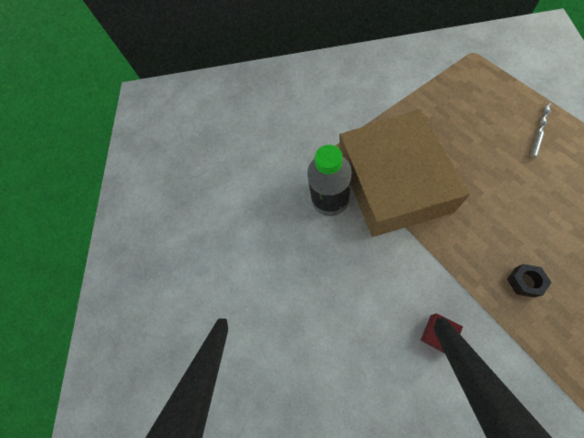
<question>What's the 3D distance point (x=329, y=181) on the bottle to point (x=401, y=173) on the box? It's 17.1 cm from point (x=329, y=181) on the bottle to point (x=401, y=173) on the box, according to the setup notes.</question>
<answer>17.1 cm.</answer>
